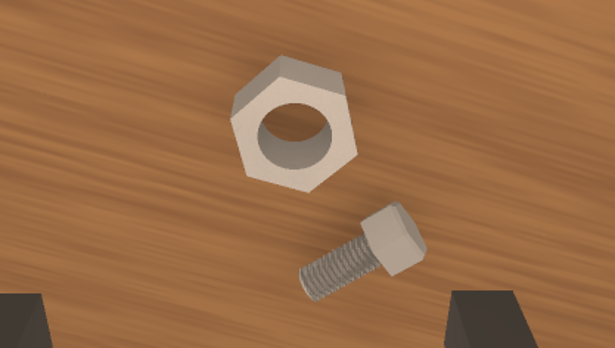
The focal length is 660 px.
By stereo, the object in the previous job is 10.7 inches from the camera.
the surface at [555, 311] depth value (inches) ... 9.4
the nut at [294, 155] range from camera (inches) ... 7.7
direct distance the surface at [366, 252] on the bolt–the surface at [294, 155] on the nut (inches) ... 1.5
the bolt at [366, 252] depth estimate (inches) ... 8.2
